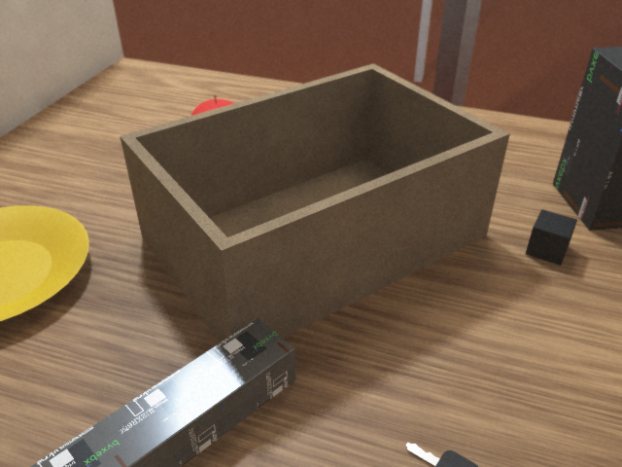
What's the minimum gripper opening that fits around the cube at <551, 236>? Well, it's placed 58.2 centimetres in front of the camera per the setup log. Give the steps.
Distance = 58.2 cm (your figure)
Edges: (532, 230), (568, 242)
Apparent span = sqrt((568 - 532)^2 + (242 - 230)^2) = 38 px
Focal length ≈ 600 px
Actual span = distance * apparent span / focal length = 58.2 * 38 / 600 = 3.7 cm
